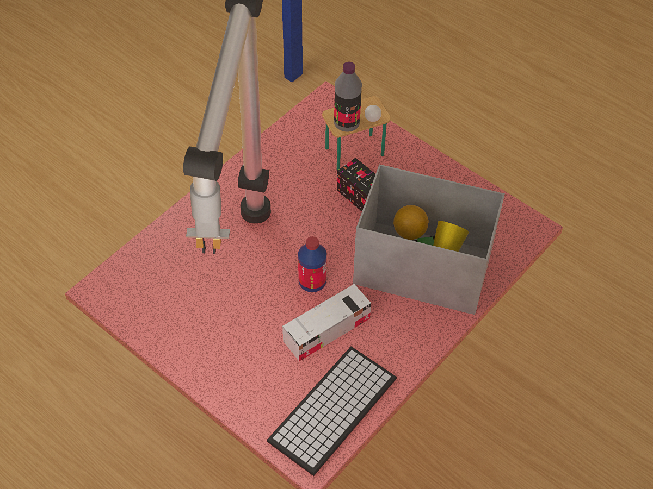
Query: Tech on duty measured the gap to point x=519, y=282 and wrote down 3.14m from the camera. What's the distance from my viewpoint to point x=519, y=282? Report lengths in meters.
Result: That's 3.14m.
